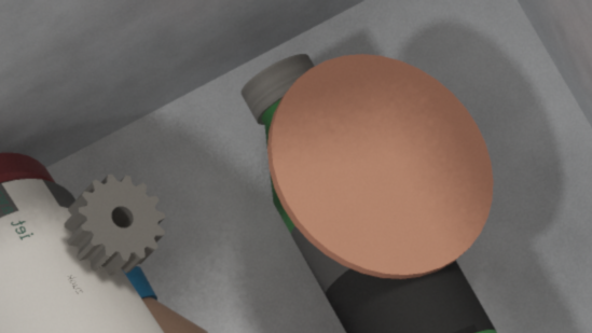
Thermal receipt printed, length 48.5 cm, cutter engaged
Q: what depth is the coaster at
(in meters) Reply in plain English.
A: Measured from the camera, the coaster is 1.39 metres away.
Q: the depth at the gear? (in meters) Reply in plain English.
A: The depth at the gear is 1.32 metres.
